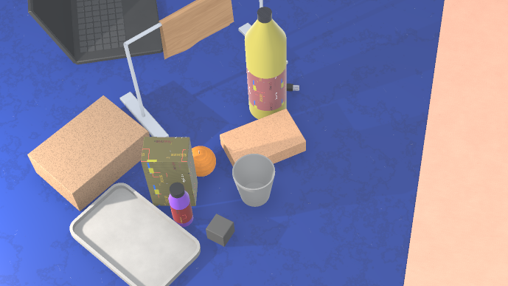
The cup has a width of 0.3 feet.
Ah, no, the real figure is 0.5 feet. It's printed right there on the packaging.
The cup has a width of 0.5 feet.
